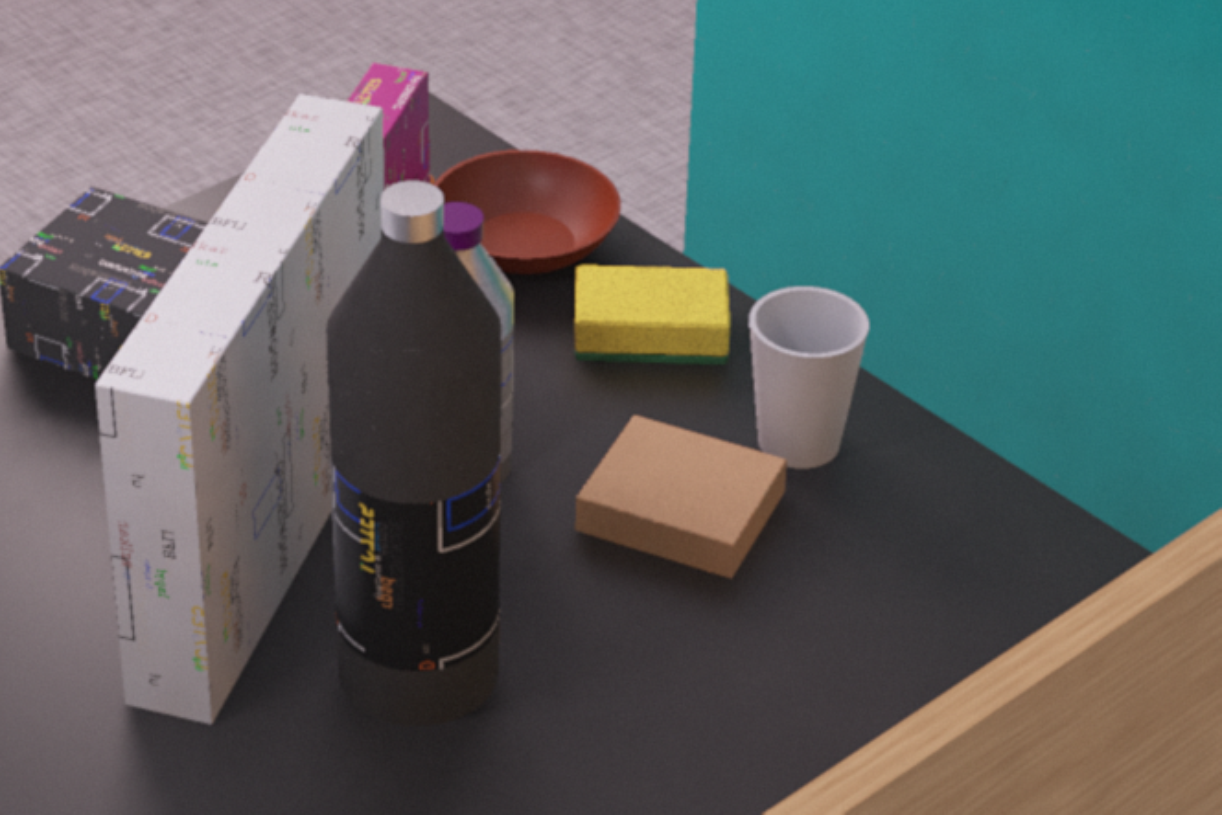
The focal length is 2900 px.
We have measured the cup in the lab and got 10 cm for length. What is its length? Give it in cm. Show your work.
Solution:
Actual span = 10.0 cm (as stated)
There's nothing to calculate: the length is 10.0 cm.
